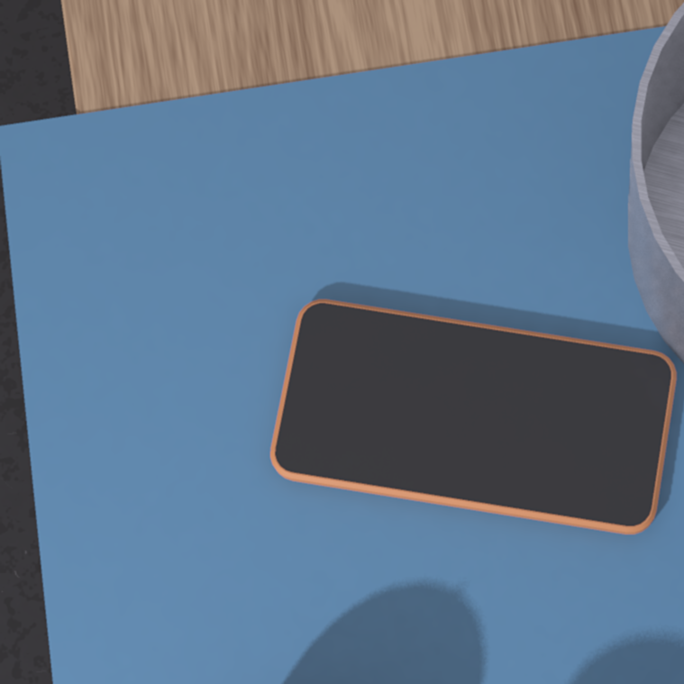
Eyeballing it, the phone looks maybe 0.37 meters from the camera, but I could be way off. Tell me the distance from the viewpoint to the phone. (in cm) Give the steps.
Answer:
Real size ≈ 15.0 cm
Edge pixels: (283, 386), (665, 446)
Size in the image = √((665 − 283)² + (446 − 386)²) = 387 px
Focal length ≈ 1890 px
Depth = focal length × real size / size in the image = 1890 × 15.0 / 387 = 73.3 cm
